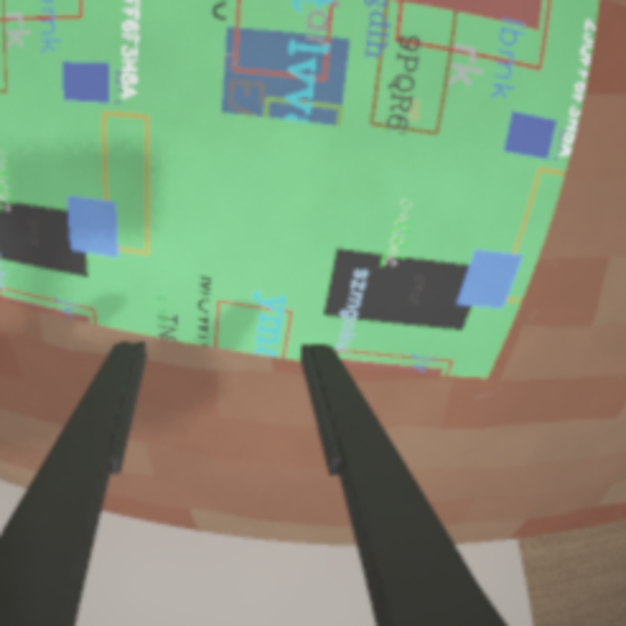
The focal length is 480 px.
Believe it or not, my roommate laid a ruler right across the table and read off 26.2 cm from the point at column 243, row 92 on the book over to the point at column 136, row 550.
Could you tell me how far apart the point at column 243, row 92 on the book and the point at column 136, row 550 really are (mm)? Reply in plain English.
That's given as 262mm.
